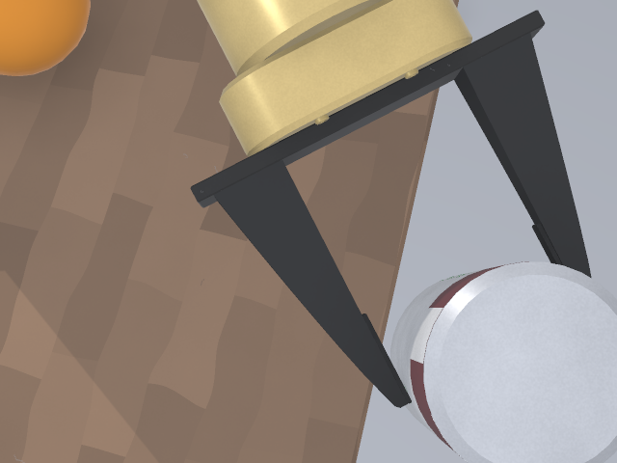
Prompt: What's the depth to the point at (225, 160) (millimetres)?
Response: Roughly 535 mm.

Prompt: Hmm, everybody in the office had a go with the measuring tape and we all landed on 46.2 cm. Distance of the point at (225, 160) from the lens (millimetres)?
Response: I'll go with the given 462 mm.

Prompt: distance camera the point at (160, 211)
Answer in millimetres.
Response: It's 452 mm away.

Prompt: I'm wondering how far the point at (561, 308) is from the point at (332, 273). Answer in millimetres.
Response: It comes to 74 mm.

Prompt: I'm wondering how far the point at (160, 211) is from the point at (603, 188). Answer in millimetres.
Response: 812 mm

